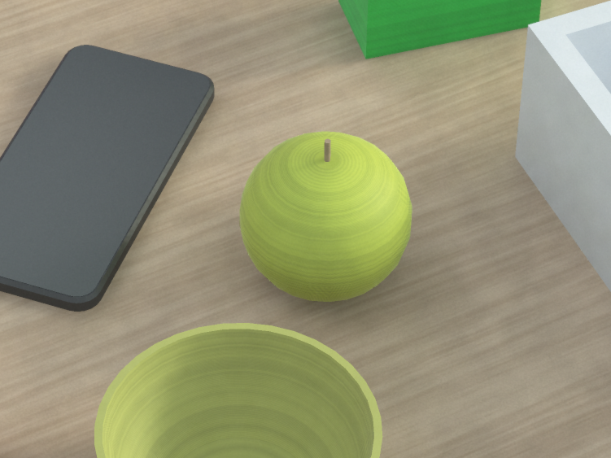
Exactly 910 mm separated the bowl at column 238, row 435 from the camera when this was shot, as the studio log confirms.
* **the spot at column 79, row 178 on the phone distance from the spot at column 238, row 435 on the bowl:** 139 mm
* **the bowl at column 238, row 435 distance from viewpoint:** 910 mm
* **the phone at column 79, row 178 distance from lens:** 993 mm
